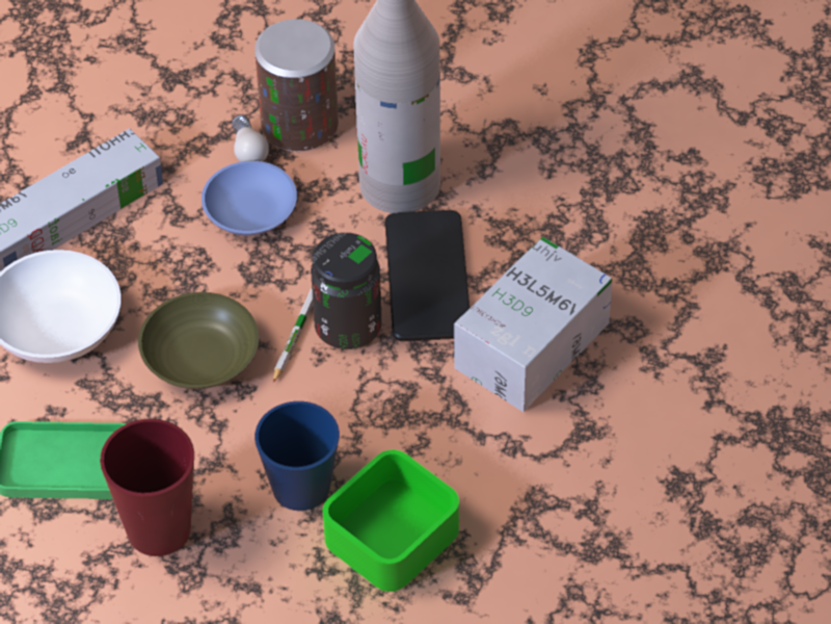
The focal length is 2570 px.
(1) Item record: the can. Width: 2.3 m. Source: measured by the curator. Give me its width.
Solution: That 2.3 m doesn't fit this picture. I'd estimate 0.07 m.
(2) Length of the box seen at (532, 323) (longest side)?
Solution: 0.14 m.
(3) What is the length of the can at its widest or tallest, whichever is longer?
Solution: 0.13 m.
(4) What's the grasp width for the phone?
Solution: 0.07 m.
